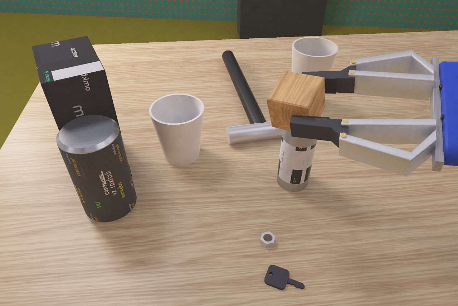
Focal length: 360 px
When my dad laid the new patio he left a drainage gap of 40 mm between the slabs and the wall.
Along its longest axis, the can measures 131 mm.
